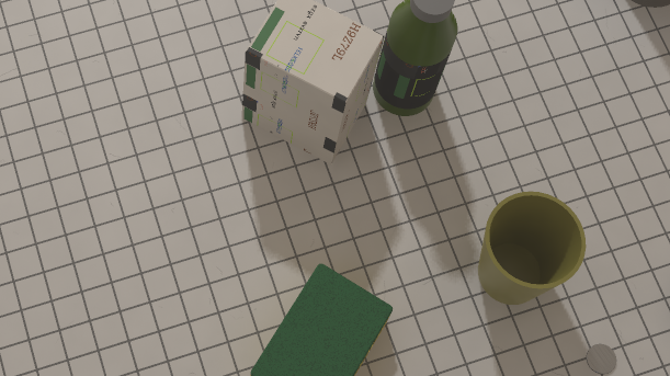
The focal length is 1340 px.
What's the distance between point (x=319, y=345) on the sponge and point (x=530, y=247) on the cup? roughly 19 centimeters
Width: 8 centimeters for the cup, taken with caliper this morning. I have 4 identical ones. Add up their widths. Going by the figure you gave, it's 32 centimeters.
